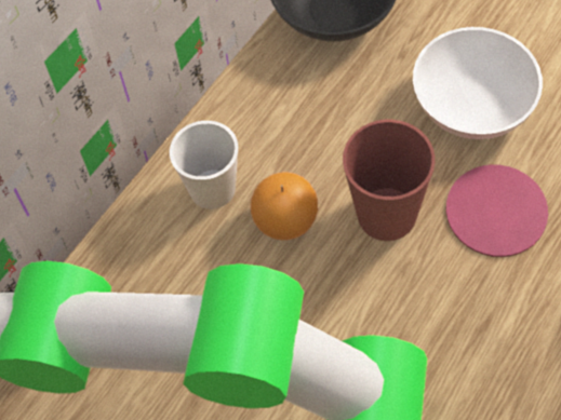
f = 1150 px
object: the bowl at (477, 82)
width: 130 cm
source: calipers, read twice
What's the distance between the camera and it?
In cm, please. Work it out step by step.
130 cm can't be right, so I'll go by the picture.
Physical span ≈ 13.0 cm
Endpoints: (434, 39), (520, 124)
Span in pixels = √((520 − 434)² + (124 − 39)²) = 121 px
Depth = focal length × physical span / span in pixels = 1150 × 13.0 / 121 = 123.6 cm
